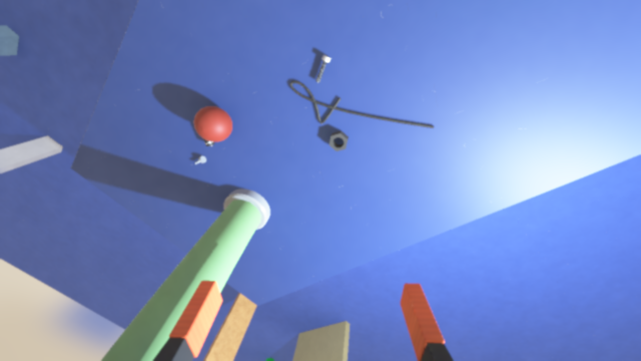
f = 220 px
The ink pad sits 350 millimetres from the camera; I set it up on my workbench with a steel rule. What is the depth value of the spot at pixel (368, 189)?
381 millimetres

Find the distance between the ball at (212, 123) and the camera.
319 millimetres

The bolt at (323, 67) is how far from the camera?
291 millimetres

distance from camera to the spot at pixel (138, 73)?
351 millimetres

